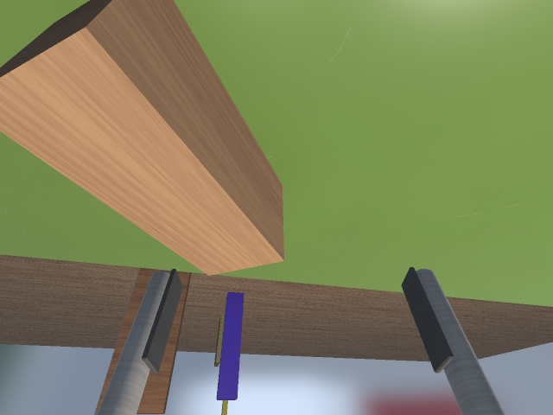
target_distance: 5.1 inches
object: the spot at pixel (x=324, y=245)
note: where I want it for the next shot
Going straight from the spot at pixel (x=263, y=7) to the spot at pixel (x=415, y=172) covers 4.8 inches.
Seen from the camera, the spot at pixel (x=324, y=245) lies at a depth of 9.3 inches.
